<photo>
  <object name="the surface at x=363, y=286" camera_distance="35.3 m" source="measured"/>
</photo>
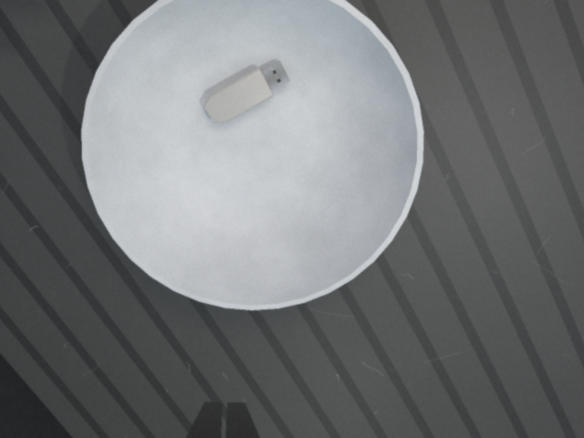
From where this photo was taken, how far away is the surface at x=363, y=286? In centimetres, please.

35.3 m can't be right. It looks like about 35.3 centimetres.

